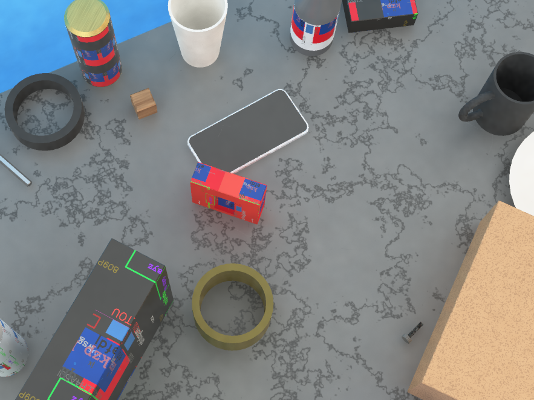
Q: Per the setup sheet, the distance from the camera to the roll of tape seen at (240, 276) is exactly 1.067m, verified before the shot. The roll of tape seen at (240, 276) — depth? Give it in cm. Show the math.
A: Distance from the camera = 106.7 cm (from the question)
Answer: 106.7 cm
